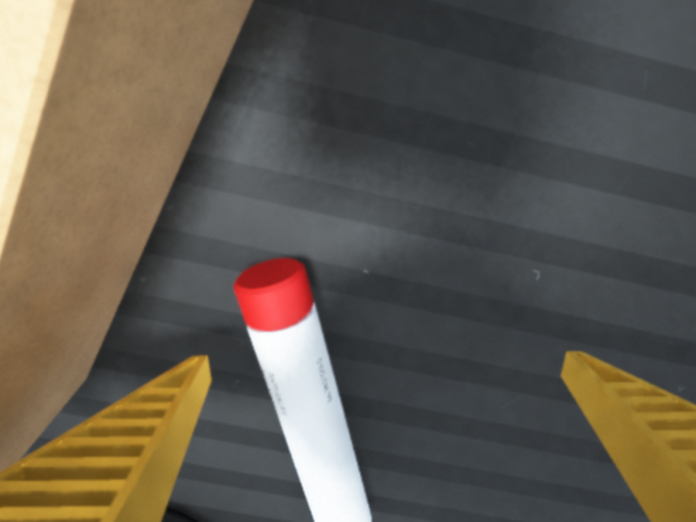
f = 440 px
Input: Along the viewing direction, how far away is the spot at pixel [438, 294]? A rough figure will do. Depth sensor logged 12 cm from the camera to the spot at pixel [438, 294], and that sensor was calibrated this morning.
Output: 12 cm.
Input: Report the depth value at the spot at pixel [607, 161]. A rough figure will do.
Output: 10 cm.
